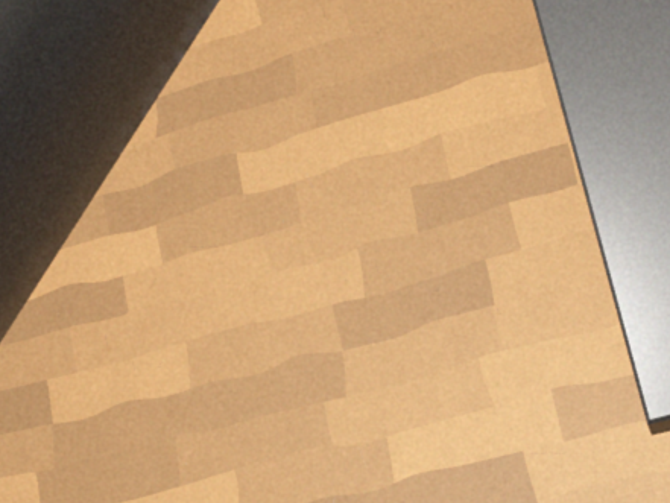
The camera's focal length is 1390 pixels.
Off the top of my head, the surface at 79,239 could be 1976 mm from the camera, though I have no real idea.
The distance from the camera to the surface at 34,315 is 1592 mm.
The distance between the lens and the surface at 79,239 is 1607 mm.
